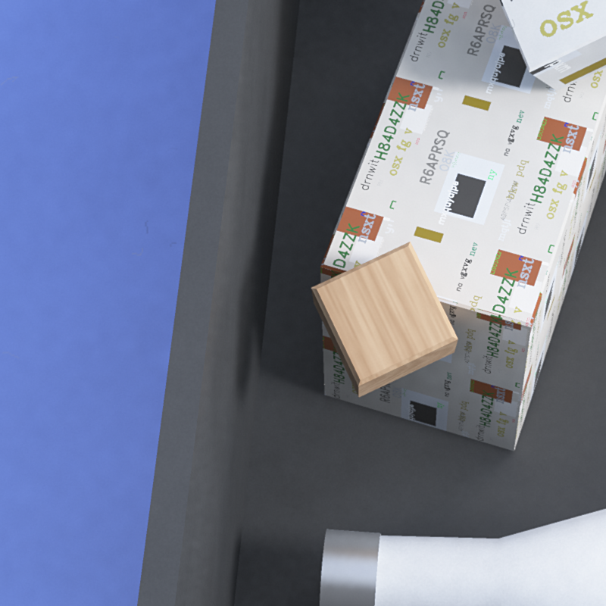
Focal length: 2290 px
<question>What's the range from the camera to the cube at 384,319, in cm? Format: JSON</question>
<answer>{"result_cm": 66.7}</answer>
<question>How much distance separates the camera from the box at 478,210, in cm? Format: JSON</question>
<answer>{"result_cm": 71}</answer>
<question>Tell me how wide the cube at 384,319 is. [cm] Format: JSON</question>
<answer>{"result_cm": 3.3}</answer>
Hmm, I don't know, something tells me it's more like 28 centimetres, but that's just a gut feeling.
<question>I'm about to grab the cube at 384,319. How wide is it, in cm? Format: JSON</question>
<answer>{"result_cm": 3.3}</answer>
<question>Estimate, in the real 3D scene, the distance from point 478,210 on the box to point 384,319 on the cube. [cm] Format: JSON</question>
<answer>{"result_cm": 6.3}</answer>
